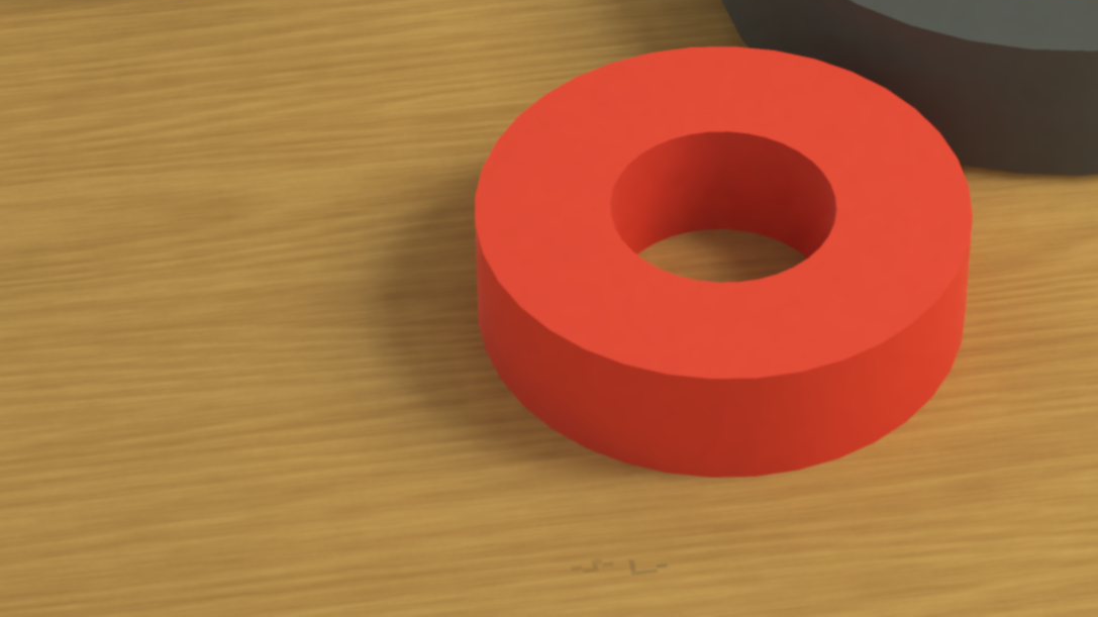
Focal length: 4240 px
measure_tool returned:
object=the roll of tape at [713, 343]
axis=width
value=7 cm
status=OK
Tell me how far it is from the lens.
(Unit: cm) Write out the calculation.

Physical span: about 7.0 cm (from the question)
Opposite edges: (477, 262), (968, 262)
Apparent span = 968 - 477 = 491 px
Depth = focal length * physical span / apparent span = 4240 * 7.0 / 491 = 60.4 cm
